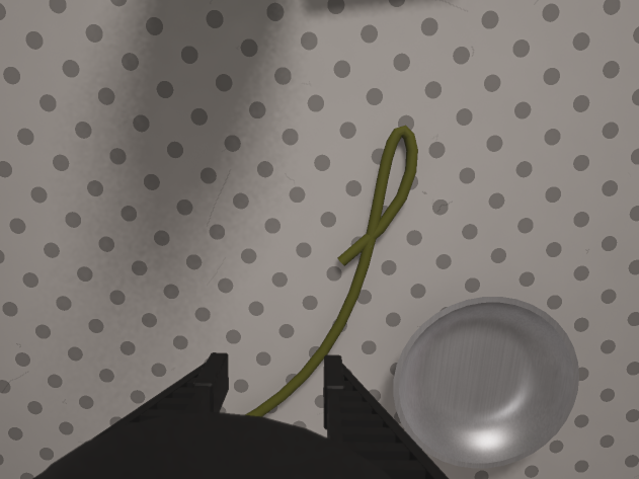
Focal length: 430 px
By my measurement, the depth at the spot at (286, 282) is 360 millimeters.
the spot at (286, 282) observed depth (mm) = 360
